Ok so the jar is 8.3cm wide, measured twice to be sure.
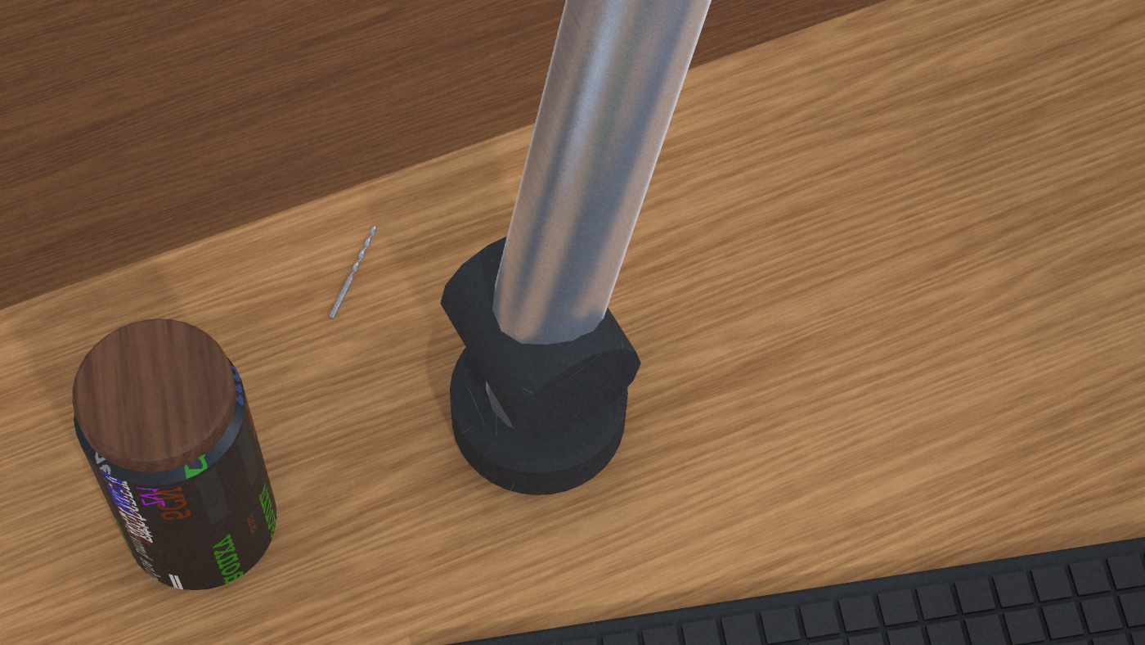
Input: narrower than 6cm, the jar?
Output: no
